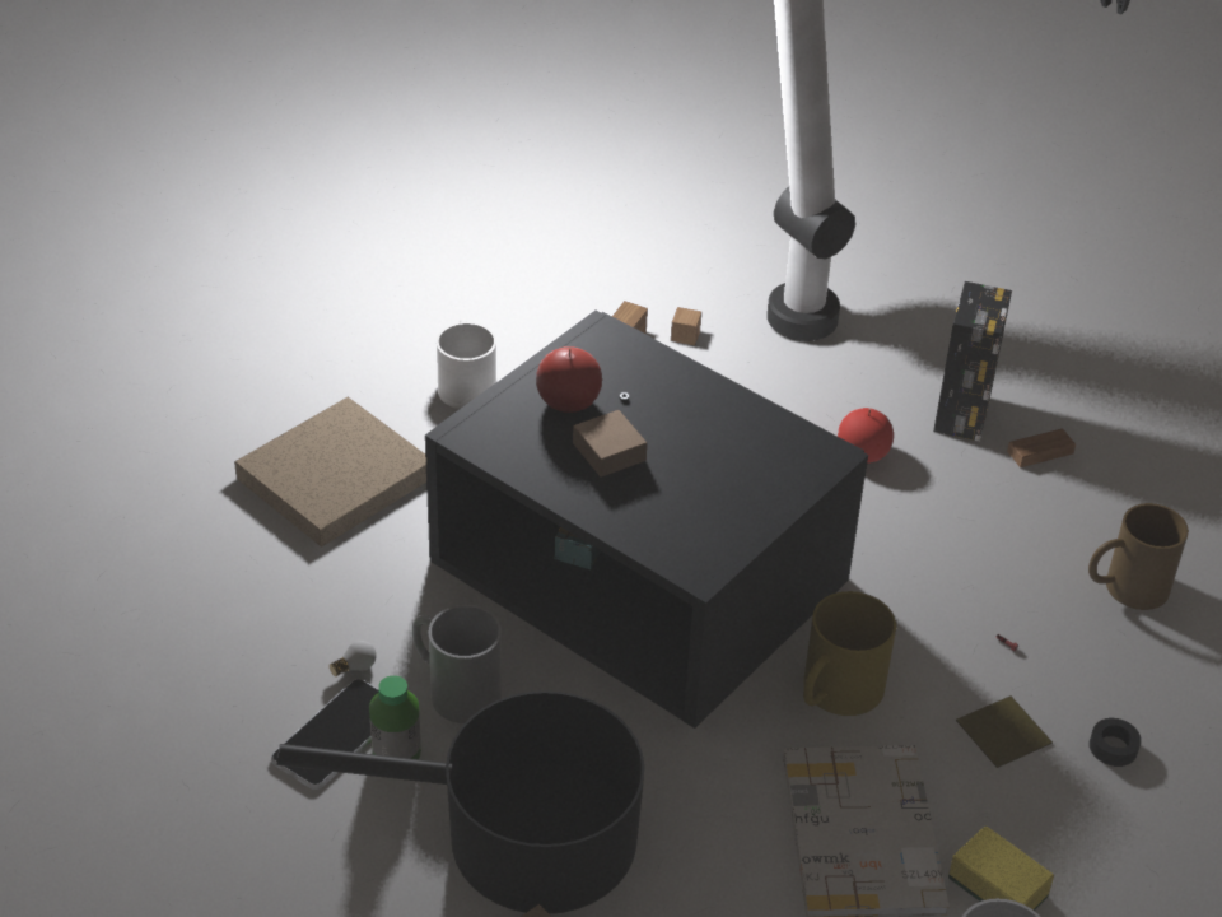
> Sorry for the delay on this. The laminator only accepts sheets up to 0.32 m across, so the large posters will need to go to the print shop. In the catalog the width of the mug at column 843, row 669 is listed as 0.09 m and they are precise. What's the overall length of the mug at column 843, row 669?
It's 0.14 m long.
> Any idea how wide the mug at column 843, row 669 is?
0.09 m
